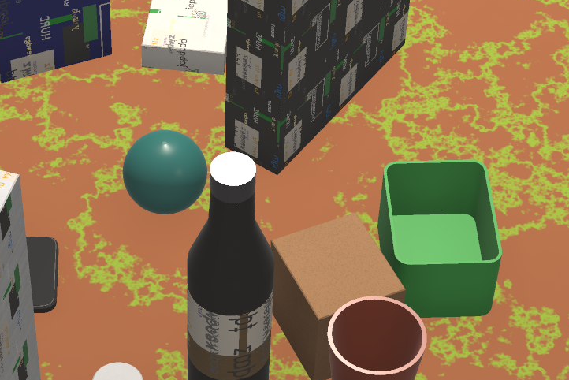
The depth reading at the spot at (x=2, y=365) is 1.193 meters.
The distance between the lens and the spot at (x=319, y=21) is 1.463 meters.
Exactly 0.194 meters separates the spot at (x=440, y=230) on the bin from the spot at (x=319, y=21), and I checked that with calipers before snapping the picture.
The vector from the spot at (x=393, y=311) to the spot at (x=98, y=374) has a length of 0.219 meters.
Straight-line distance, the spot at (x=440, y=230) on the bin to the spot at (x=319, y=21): 0.194 meters.
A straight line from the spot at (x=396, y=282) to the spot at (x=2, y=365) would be 0.317 meters long.
